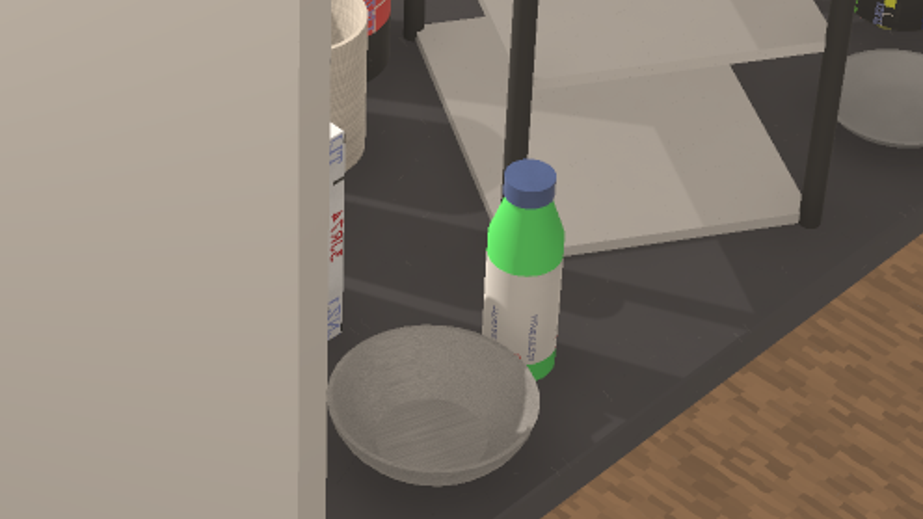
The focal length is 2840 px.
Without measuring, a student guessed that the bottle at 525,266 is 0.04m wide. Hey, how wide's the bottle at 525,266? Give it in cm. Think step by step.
Depth ≈ 167.0 cm
Edge pixels: (487, 266), (561, 272)
Apparent size = √((561 - 487)² + (272 - 266)²) = 74 px
Actual size = depth × apparent size / focal length = 167.0 × 74 / 2840 = 4.4 cm
